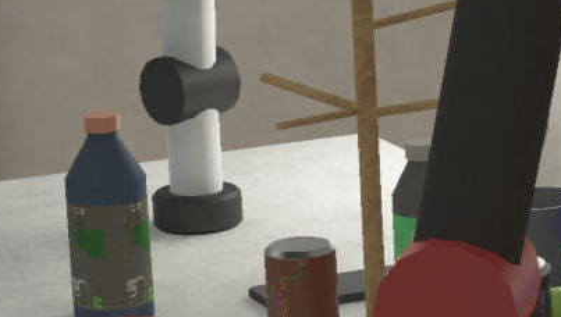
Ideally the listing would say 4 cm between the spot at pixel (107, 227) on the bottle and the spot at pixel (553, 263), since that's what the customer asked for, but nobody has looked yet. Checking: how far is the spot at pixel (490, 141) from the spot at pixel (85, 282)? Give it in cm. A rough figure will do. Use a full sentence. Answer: Measured point to point, the spot at pixel (490, 141) and the spot at pixel (85, 282) are 59 cm apart.
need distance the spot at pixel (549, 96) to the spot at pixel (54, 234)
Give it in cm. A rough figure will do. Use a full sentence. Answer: From the spot at pixel (549, 96) to the spot at pixel (54, 234) it is 90 cm.
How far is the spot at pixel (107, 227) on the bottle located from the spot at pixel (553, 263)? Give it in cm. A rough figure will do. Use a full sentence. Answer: The straight-line distance between the spot at pixel (107, 227) on the bottle and the spot at pixel (553, 263) is 38 cm.
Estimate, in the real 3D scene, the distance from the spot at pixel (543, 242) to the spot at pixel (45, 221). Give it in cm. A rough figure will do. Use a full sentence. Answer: The vector from the spot at pixel (543, 242) to the spot at pixel (45, 221) has a length of 58 cm.
